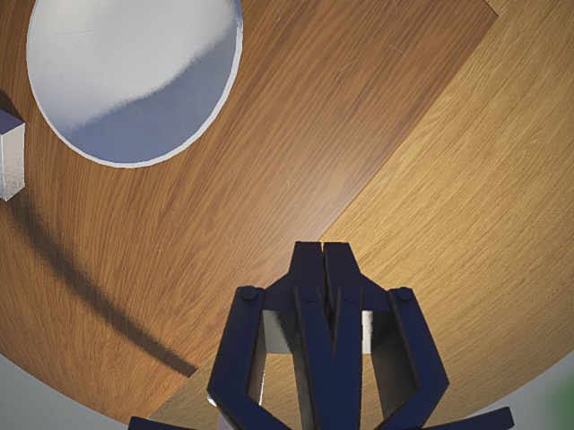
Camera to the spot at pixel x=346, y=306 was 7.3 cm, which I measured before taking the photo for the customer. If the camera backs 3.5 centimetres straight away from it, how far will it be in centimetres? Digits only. 10.8
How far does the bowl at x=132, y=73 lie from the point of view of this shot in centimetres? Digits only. 17
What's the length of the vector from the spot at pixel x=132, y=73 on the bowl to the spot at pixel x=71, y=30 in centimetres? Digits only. 6.4
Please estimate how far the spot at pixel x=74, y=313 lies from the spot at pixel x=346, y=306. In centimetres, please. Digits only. 46.2
